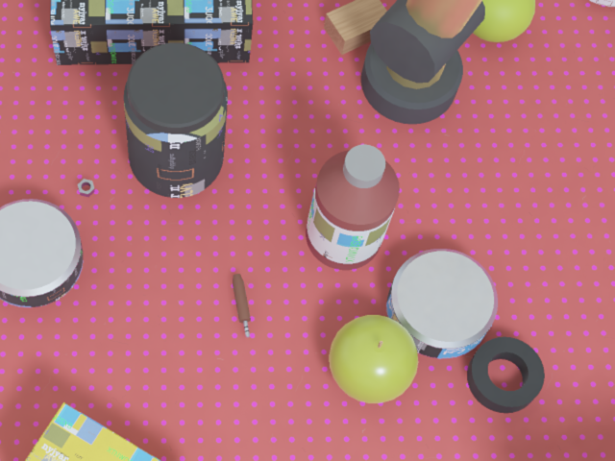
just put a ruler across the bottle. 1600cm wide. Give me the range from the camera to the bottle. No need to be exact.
It's roughly 96cm from the lens.
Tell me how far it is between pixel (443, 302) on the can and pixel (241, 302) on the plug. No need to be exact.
16cm
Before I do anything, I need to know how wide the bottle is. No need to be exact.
Roughly 6cm. The 1600cm figure must have the wrong number or unit.
